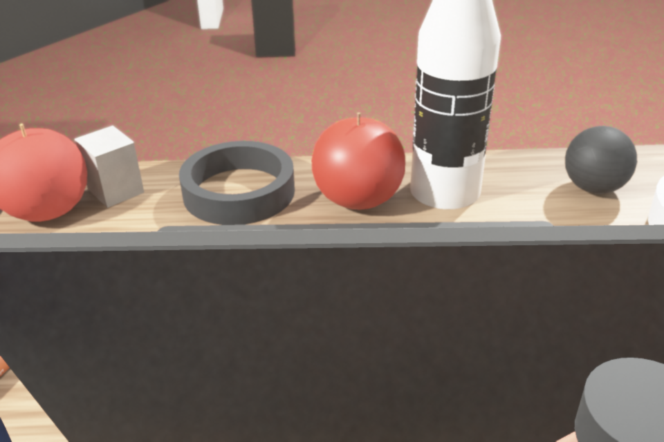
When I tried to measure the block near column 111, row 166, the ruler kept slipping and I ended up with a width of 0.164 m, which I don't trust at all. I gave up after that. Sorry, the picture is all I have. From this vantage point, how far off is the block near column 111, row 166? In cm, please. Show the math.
Physical size ~ 4.2 cm
Endpoints: (87, 172), (137, 159)
Size in the image = sqrt((137 - 87)**2 + (172 - 159)**2) = 52 px
Focal length ~ 710 px
Depth = focal length * physical size / size in the image = 710 * 4.2 / 52 = 57.3 cm
